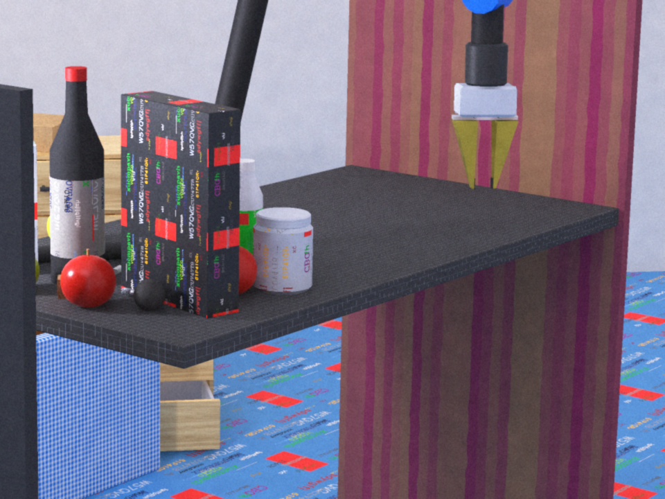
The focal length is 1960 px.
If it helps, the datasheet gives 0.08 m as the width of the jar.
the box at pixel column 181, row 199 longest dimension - 0.28 m
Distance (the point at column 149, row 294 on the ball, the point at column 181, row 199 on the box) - 0.13 m
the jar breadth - 0.08 m
